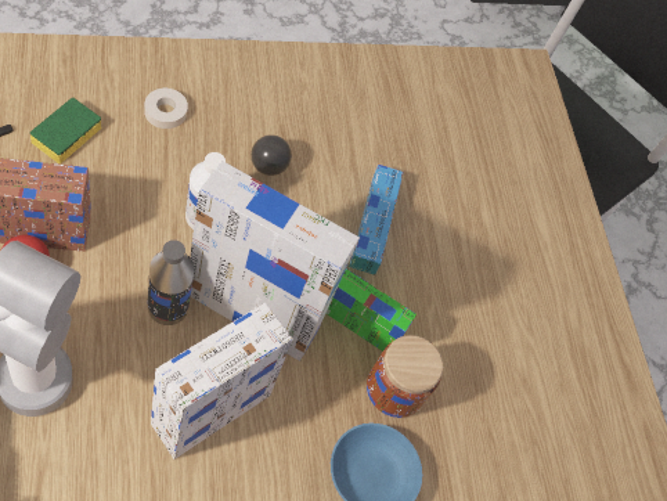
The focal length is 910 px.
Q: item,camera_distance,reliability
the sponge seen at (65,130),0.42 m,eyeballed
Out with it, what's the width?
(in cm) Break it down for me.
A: Distance ≈ 146.0 cm
Edge pixels: (52, 114), (80, 146)
Span in the image = √((80 - 52)² + (146 - 114)²) = 43 px
Real span = distance × span in the image / focal length = 146.0 × 43 / 910 = 6.9 cm
